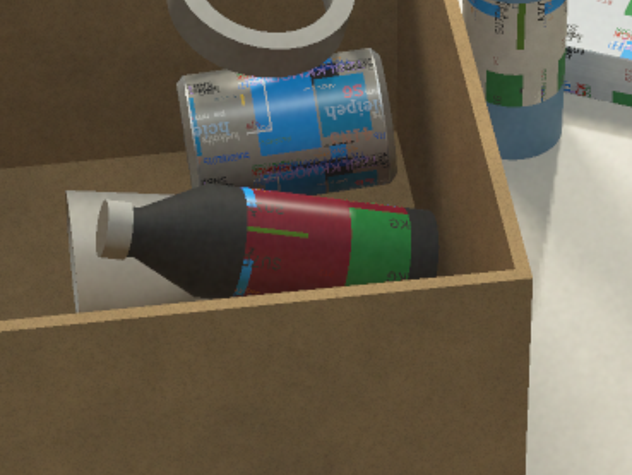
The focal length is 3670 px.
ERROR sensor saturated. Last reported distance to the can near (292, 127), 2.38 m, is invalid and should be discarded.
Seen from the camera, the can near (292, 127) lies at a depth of 1.94 m.
